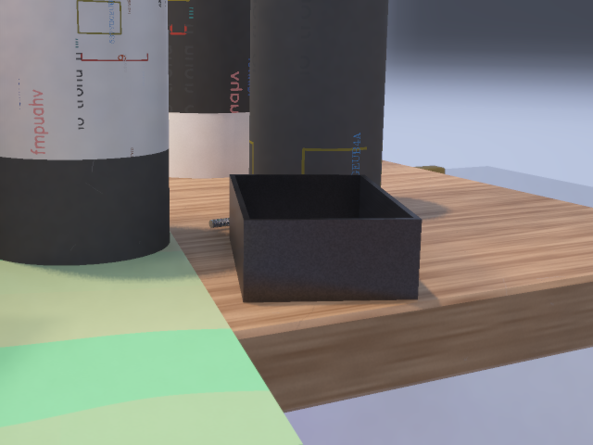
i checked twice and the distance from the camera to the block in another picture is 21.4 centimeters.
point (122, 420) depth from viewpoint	19.6 centimeters.
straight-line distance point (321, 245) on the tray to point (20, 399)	11.4 centimeters.
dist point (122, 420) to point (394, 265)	12.2 centimeters.
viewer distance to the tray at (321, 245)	28.5 centimeters.
